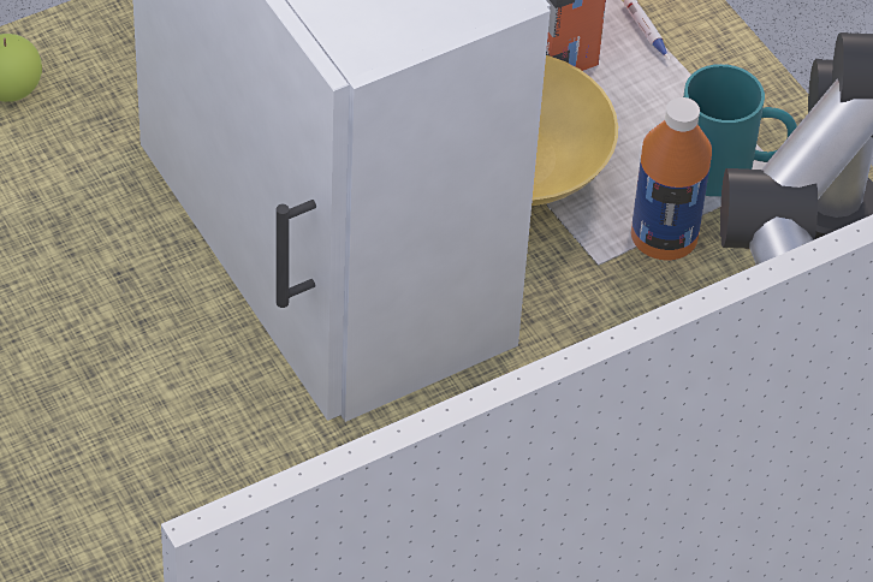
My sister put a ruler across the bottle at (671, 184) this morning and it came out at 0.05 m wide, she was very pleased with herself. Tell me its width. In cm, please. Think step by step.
True size = 5.0 cm, as given
So the width is 5.0 cm.
